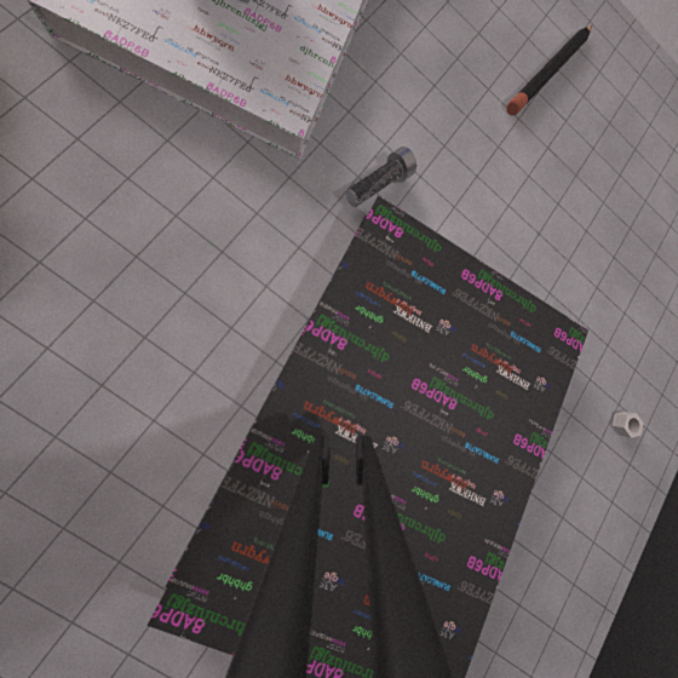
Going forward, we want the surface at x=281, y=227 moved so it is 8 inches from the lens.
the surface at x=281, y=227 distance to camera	7 inches.
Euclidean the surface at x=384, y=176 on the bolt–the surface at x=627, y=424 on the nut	10 inches.
